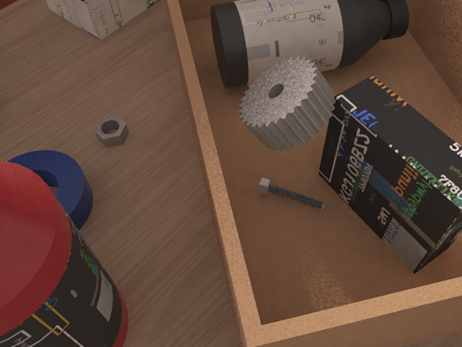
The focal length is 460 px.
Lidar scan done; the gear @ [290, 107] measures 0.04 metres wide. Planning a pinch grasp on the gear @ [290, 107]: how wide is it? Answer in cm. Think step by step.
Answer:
Real size = 4.0 cm (as stated)
So the width is 4.0 cm.
